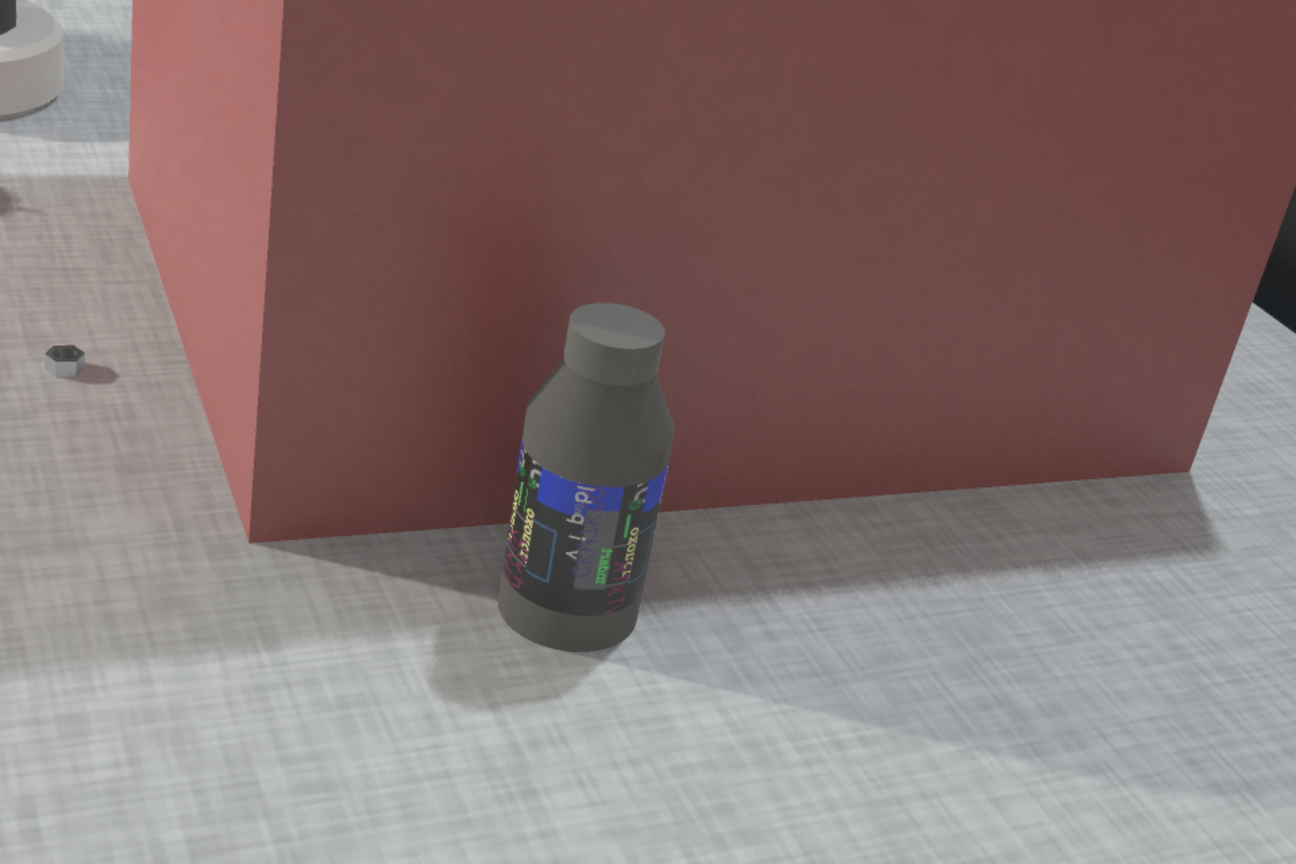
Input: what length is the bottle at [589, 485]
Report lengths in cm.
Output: Approximately 11.5 centimetres.
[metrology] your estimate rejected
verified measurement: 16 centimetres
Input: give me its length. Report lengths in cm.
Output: 16 centimetres.
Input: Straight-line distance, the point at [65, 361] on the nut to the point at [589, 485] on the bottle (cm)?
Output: Approximately 33.7 centimetres.
